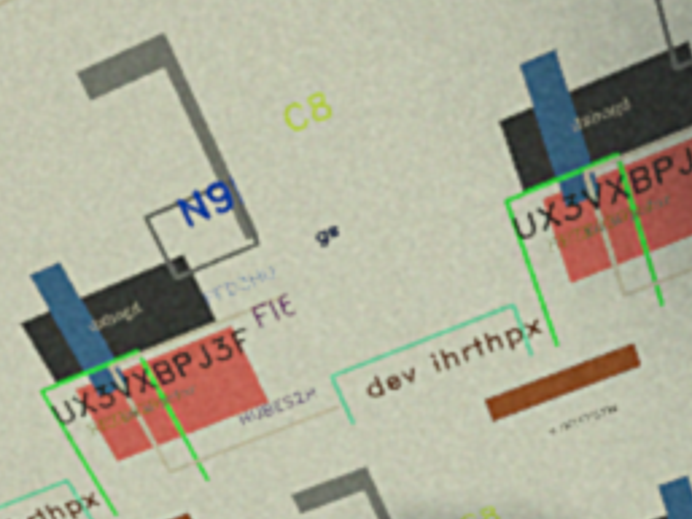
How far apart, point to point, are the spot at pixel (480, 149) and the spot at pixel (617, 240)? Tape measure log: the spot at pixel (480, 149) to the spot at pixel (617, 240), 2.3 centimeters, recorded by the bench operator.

Straight line: 2.3 centimeters.

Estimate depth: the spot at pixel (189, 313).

16.5 centimeters from the camera.

